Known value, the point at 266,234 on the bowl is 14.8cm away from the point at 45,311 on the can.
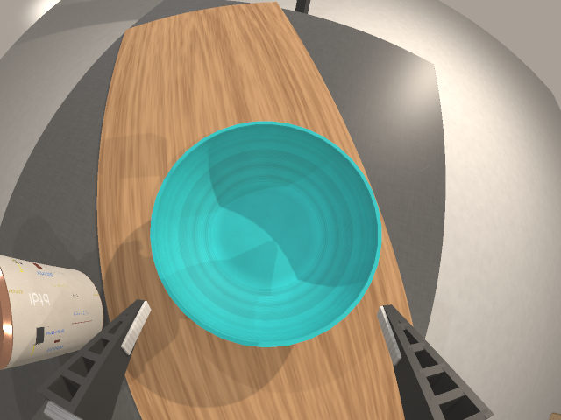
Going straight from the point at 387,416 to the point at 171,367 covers 17cm.
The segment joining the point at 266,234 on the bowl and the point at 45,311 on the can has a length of 14.8cm.
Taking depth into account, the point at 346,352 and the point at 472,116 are 176.2cm apart.
